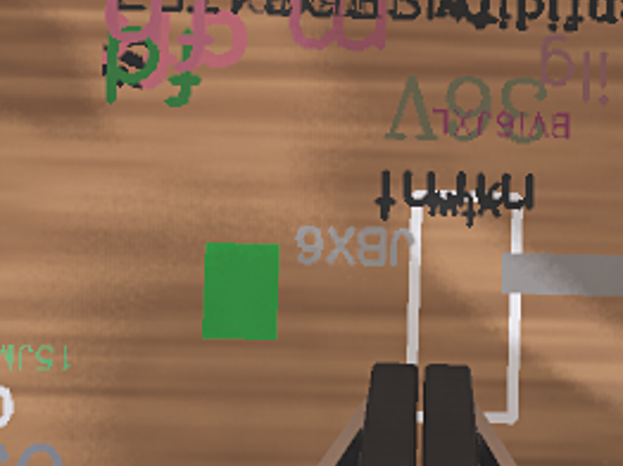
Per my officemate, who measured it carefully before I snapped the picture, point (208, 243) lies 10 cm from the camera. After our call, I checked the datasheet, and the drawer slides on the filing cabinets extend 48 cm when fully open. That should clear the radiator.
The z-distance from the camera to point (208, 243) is 10 cm.
